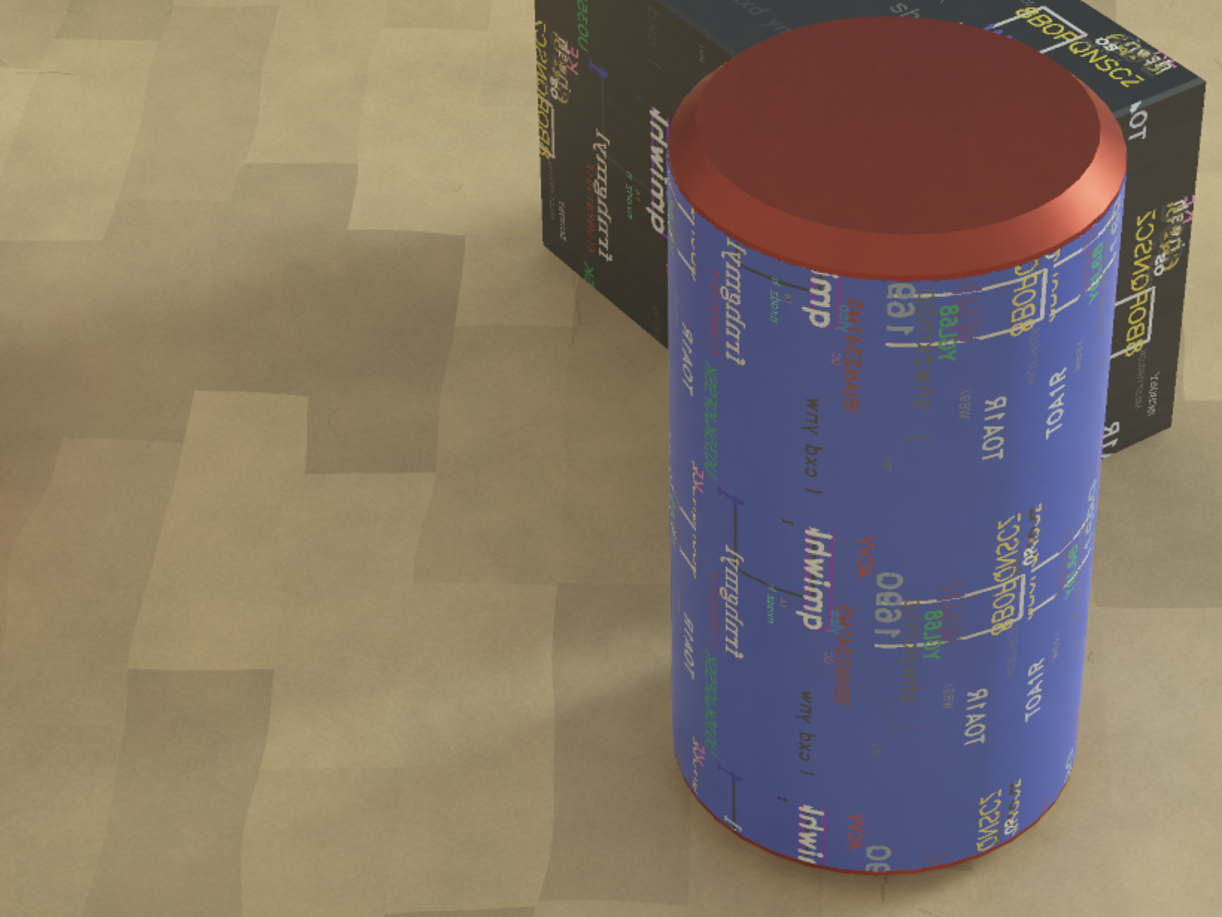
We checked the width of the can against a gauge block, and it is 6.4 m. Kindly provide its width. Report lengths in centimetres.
It looks closer to 6.4 cm, so I'd double-check that 6.4 m.
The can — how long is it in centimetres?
13.3 cm
